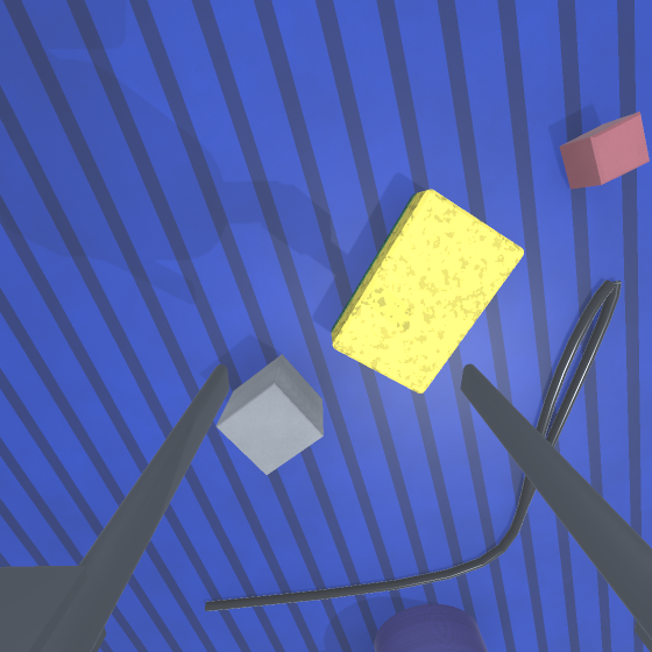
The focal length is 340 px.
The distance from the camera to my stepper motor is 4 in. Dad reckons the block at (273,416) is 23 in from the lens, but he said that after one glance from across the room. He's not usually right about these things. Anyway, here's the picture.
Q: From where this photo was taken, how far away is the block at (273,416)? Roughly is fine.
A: 7 in
